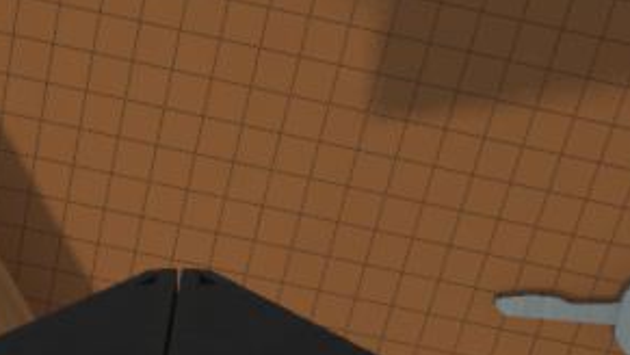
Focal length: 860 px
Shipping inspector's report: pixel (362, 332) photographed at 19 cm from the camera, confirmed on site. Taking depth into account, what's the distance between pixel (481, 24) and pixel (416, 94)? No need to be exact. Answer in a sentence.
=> The distance from pixel (481, 24) to pixel (416, 94) is 2 cm.
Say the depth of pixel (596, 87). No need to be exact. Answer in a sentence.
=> Pixel (596, 87) sits 18 cm from the camera.
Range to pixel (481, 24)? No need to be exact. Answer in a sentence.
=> The camera depth at pixel (481, 24) is 17 cm.
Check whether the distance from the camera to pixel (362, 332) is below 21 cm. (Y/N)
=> Y
